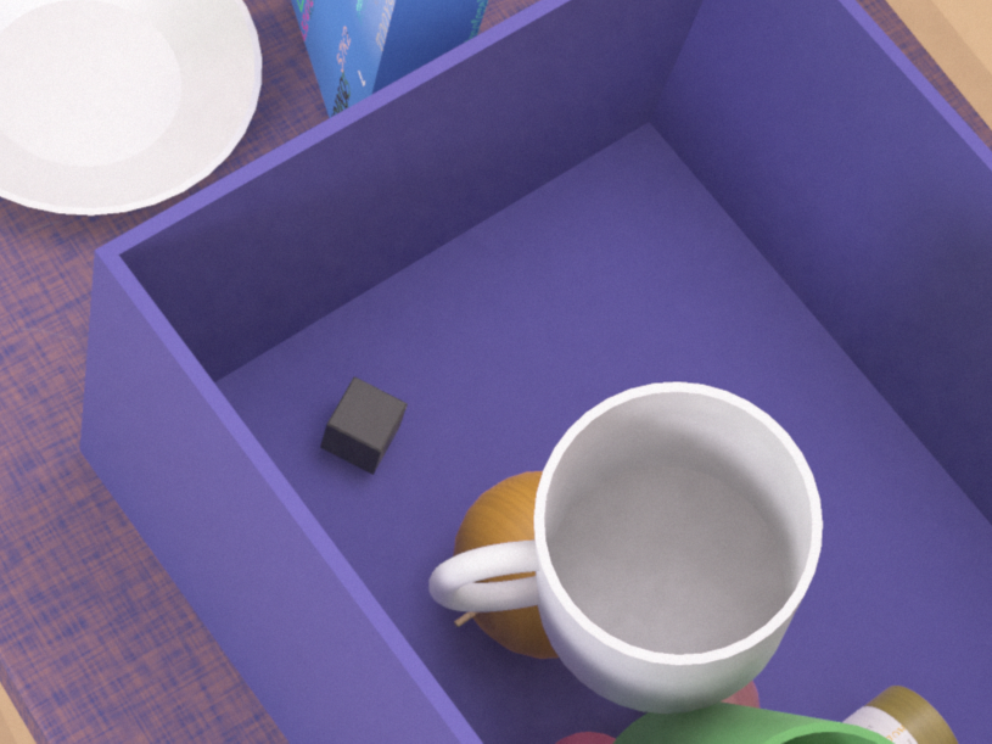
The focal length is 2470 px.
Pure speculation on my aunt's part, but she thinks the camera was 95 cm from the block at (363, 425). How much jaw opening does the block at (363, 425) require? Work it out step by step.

Distance from the camera ≈ 97.4 cm
Edge pixels: (335, 410), (391, 440)
Span in pixels = sqrt((391 - 335)^2 + (440 - 410)^2) = 64 px
Physical span = distance from the camera * span in pixels / focal length = 97.4 * 64 / 2470 = 2.5 cm
